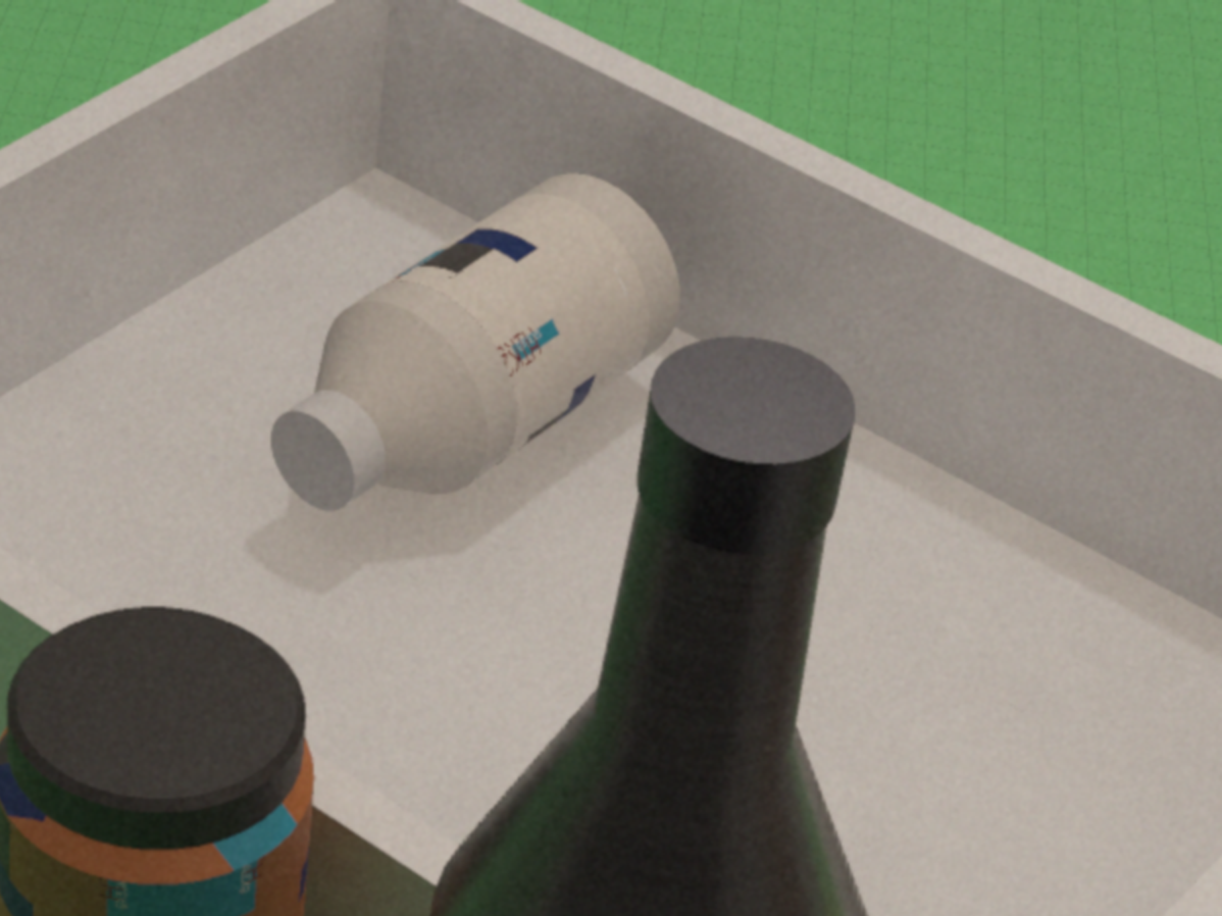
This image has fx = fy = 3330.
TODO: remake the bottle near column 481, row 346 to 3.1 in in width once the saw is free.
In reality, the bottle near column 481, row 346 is 2.3 in wide.
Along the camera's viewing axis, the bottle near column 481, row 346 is 35.4 in out.
